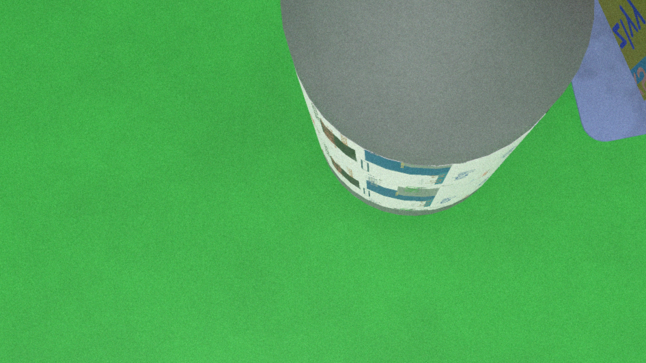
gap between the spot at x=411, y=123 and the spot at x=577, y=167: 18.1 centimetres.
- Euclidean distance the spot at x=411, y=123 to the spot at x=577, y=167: 18.1 centimetres
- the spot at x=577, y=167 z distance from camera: 36.7 centimetres
